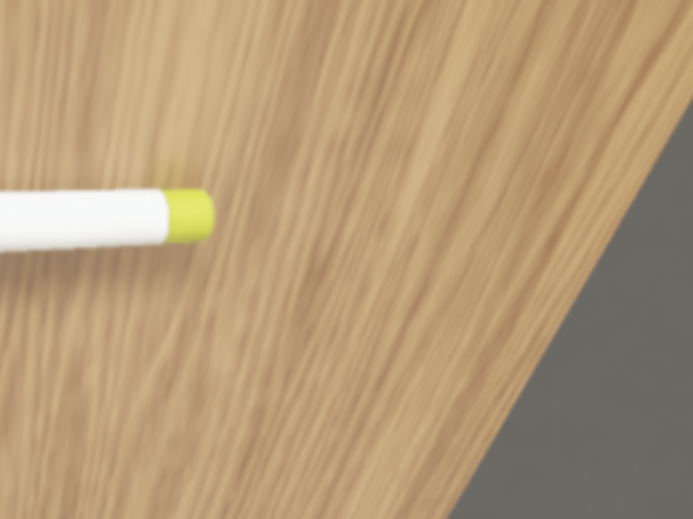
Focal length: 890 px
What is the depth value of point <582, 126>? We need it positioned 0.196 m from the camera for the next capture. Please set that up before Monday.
About 0.232 m.
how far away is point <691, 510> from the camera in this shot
Roughly 0.46 m.
